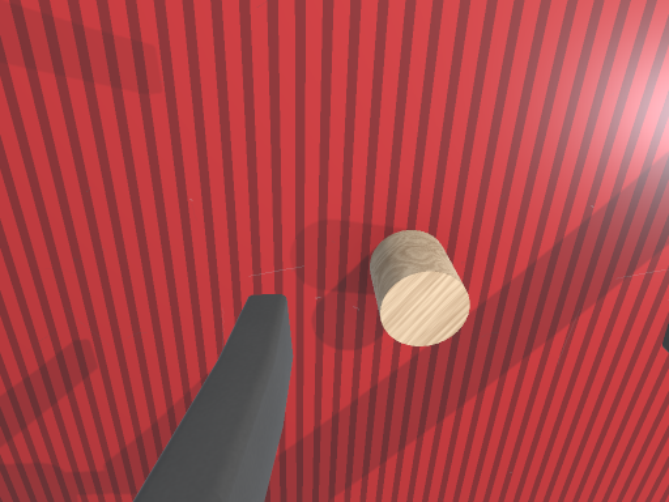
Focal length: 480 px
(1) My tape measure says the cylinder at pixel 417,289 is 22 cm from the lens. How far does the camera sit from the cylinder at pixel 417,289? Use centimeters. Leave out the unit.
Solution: 22
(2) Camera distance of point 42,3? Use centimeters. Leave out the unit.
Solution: 19.9
